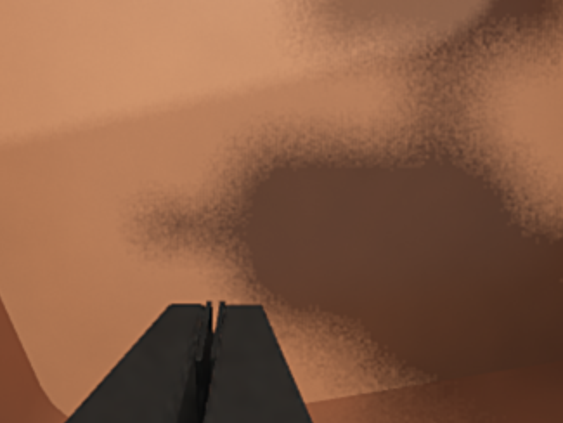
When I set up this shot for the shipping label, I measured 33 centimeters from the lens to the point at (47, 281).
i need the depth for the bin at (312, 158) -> 29.8 centimeters
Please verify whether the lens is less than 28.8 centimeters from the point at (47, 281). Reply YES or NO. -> NO
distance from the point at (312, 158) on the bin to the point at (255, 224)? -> 3.7 centimeters
